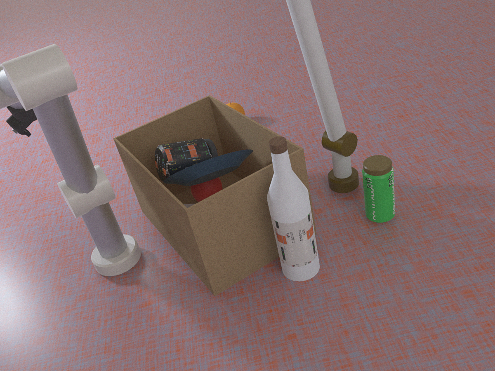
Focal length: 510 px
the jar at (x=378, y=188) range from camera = 104.2 centimeters
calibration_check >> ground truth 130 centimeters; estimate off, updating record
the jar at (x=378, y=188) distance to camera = 130 centimeters
